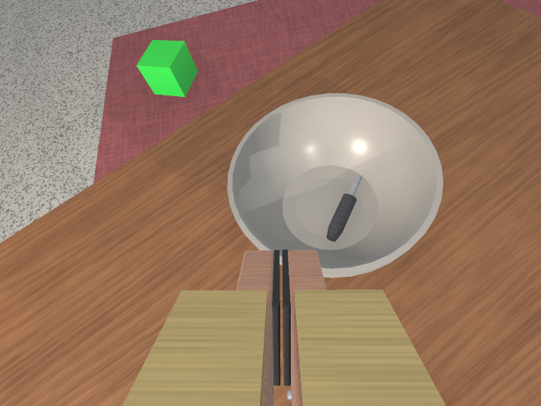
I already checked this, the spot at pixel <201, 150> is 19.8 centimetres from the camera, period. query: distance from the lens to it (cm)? The distance between the lens and the spot at pixel <201, 150> is 19.8 centimetres.
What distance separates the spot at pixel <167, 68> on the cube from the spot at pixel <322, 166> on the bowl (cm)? The 3D distance between the spot at pixel <167, 68> on the cube and the spot at pixel <322, 166> on the bowl comes to 11.7 centimetres.
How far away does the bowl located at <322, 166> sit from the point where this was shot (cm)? Along the camera's viewing axis, the bowl located at <322, 166> is 17.4 centimetres out.
